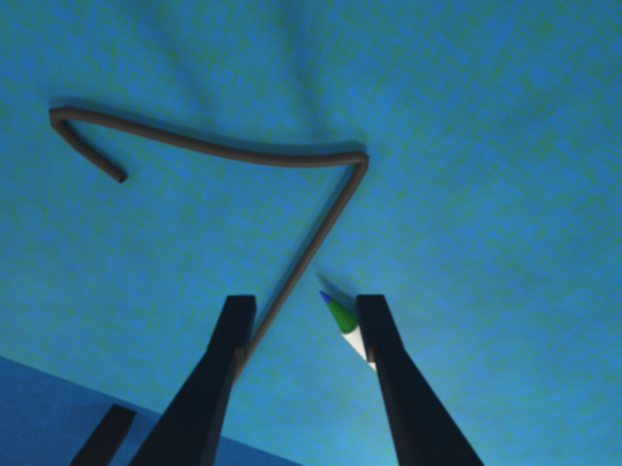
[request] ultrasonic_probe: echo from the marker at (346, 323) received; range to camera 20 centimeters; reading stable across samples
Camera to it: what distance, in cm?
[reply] 20 cm
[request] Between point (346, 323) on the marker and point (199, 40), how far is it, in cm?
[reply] ~20.3 cm
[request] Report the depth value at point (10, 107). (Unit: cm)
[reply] ~16.4 cm
